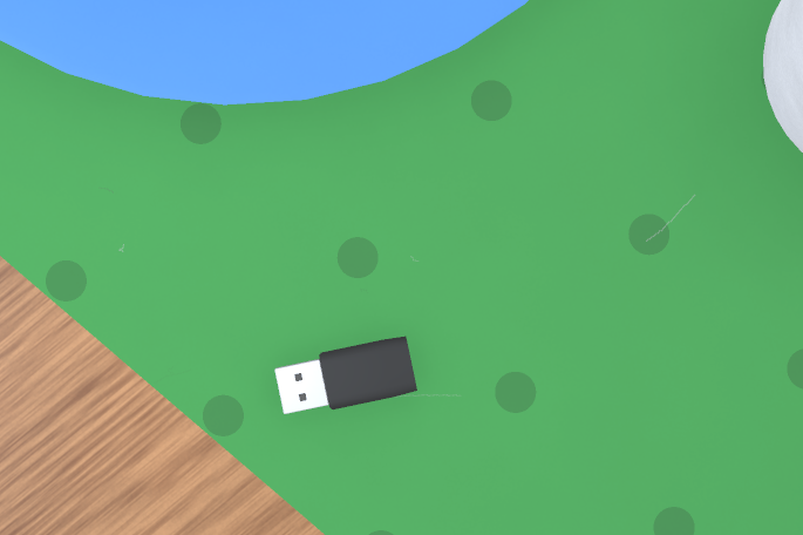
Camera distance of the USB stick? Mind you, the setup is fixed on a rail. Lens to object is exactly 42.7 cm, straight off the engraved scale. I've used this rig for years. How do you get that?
Distance from the camera = 42.7 cm, as given
Answer: 42.7 cm
